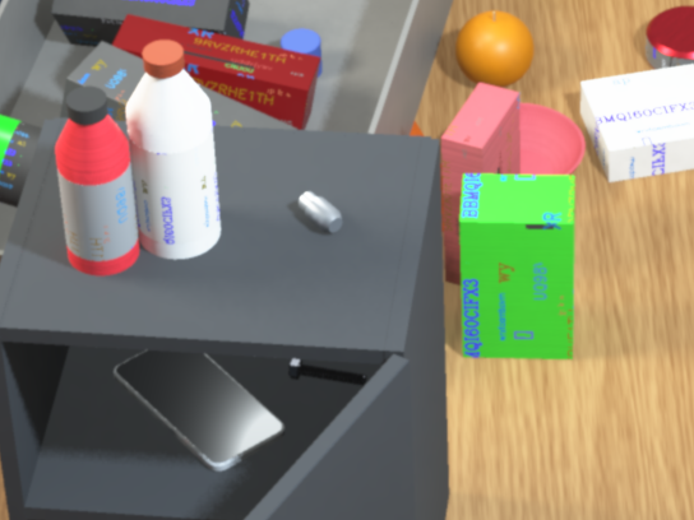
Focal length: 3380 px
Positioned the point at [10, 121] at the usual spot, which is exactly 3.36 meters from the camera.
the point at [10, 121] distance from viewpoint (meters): 3.36
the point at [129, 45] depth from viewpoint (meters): 3.58
